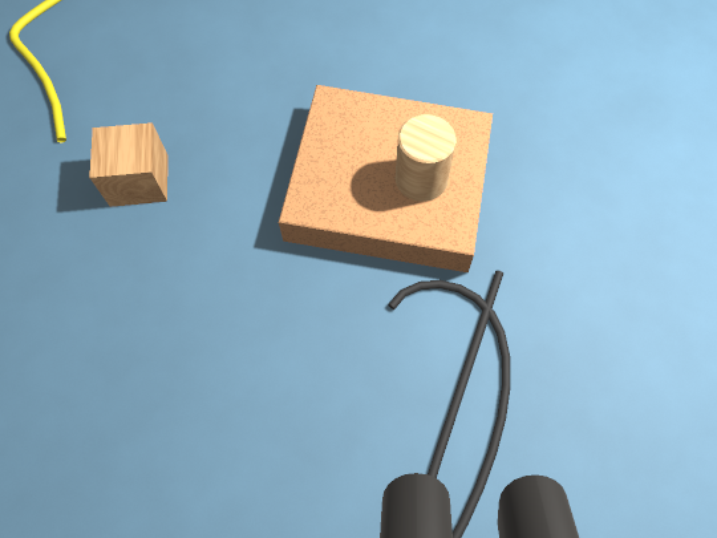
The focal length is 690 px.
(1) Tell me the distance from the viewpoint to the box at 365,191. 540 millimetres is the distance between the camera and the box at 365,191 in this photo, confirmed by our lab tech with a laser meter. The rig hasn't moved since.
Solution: 540 millimetres.
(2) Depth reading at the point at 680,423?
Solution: 498 millimetres.
